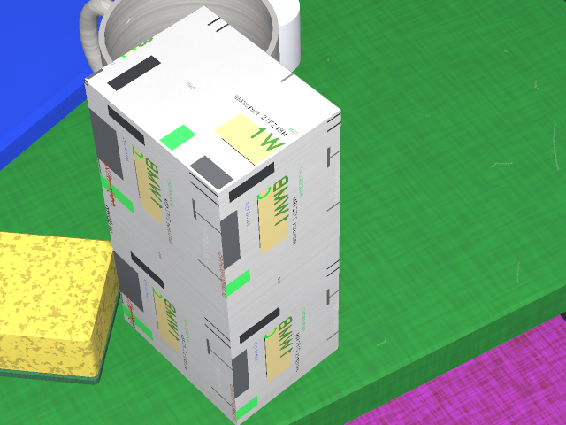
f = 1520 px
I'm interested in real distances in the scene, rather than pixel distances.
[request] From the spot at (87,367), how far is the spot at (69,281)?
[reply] 43 millimetres
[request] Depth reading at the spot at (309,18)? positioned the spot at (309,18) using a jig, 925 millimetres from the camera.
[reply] 925 millimetres
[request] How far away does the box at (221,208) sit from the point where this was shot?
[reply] 615 millimetres
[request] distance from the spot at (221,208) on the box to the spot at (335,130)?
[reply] 63 millimetres
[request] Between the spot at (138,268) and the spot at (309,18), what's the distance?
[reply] 261 millimetres
